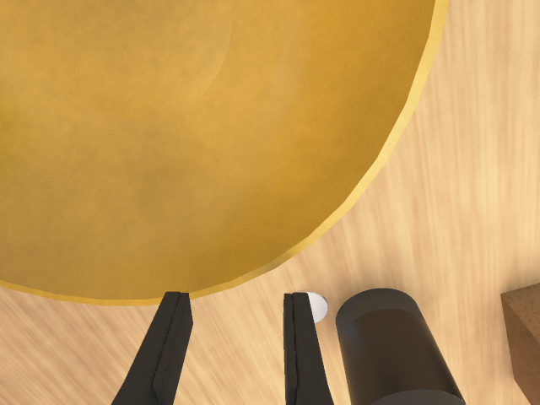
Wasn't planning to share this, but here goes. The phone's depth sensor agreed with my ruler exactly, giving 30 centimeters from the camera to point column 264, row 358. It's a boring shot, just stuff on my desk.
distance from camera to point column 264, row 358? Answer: According to the information above, 30 centimeters.
